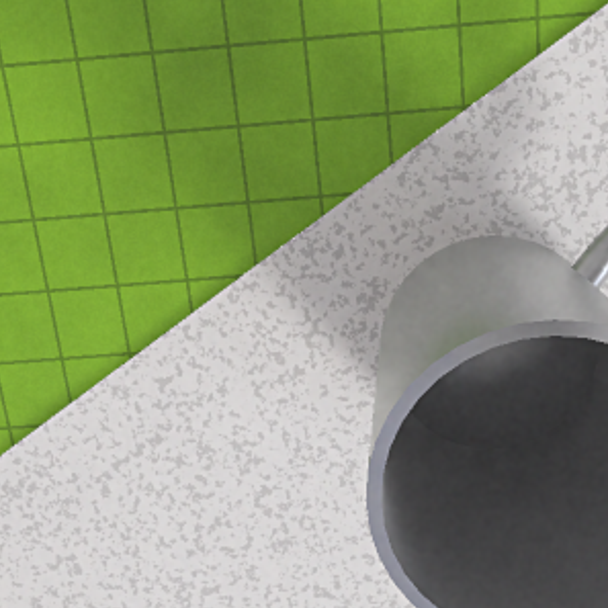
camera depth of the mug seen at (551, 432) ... 26.7 centimeters
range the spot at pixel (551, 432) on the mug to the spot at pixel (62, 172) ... 16.9 centimeters
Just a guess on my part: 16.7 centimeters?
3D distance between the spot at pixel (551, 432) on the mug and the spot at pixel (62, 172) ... 16.9 centimeters
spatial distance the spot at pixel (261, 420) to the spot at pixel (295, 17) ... 12.2 centimeters
